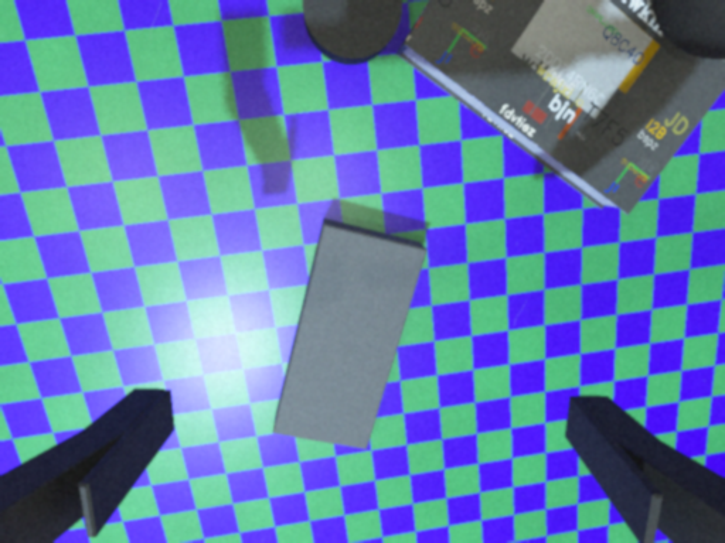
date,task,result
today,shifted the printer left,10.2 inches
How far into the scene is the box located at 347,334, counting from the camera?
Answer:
8.7 inches
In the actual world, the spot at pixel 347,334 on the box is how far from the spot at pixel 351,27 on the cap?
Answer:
5.3 inches
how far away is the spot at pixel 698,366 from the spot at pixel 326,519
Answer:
9.3 inches
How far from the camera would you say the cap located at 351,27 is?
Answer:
7.5 inches
